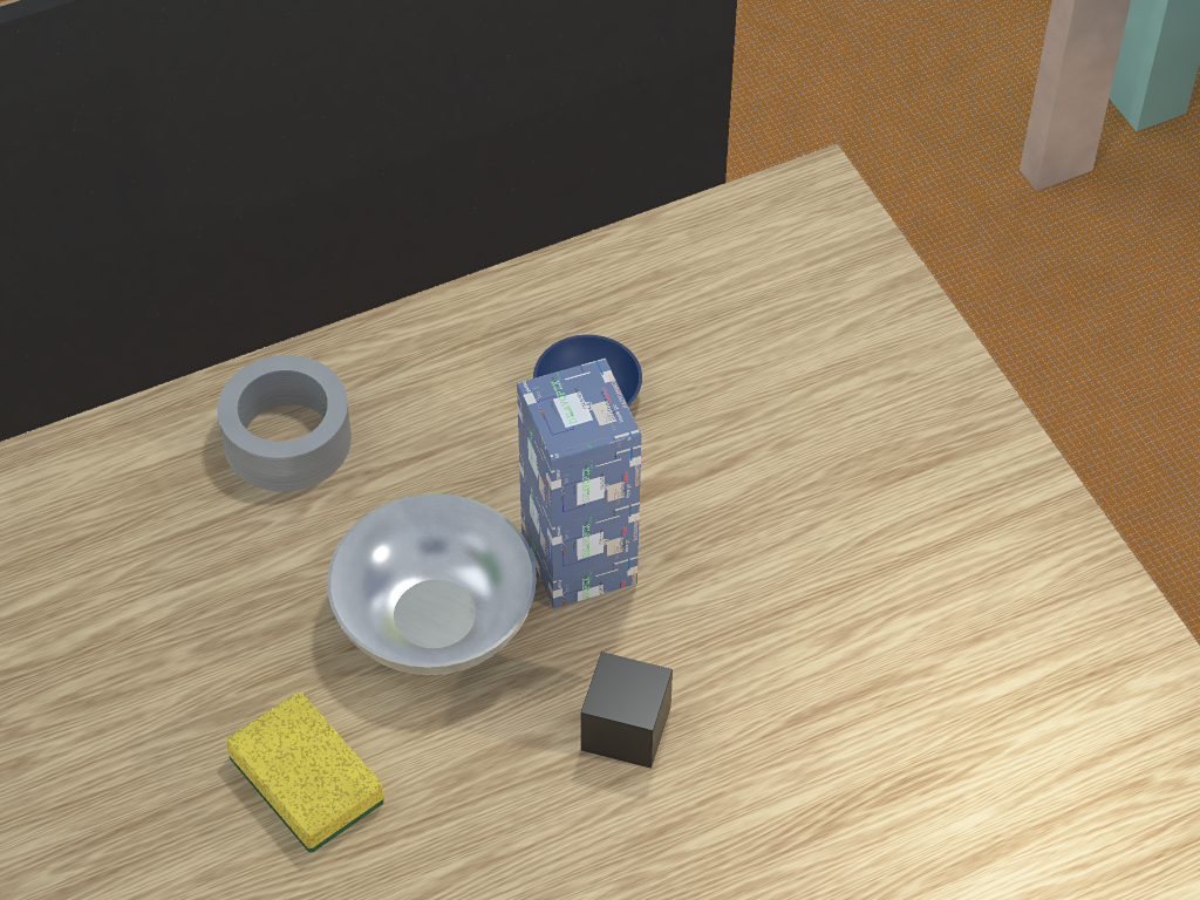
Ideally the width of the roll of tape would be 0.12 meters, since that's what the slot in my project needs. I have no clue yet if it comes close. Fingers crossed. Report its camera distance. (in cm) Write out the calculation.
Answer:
Physical span: about 10.7 cm
Endpoints: (221, 431), (349, 415)
Span in the image = sqrt((349 - 221)^2 + (431 - 415)^2) = 129 px
Focal length: about 2670 px
Depth = focal length * physical span / span in the image = 2670 * 10.7 / 129 = 221.5 cm
